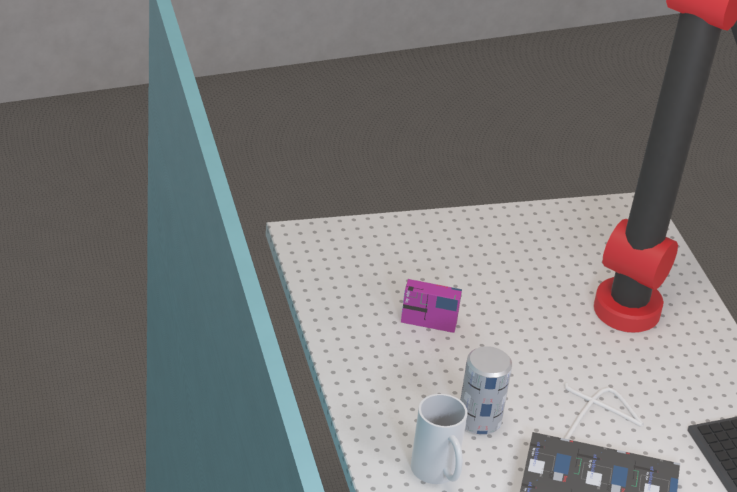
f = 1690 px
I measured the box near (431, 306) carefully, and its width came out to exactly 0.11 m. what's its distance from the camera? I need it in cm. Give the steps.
Physical size = 11.0 cm, as given
Edge pixels: (403, 300), (458, 311)
Size in the image = √((458 - 403)² + (311 - 300)²) = 56 px
Distance = focal length · physical size / size in the image = 1690 · 11.0 / 56 = 332.0 cm
